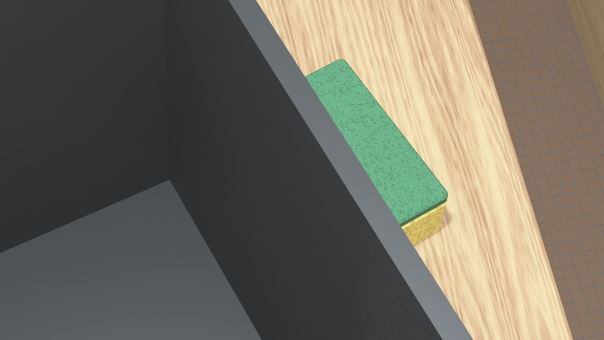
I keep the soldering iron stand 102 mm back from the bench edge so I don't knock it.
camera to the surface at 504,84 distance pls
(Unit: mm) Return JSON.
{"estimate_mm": 1765}
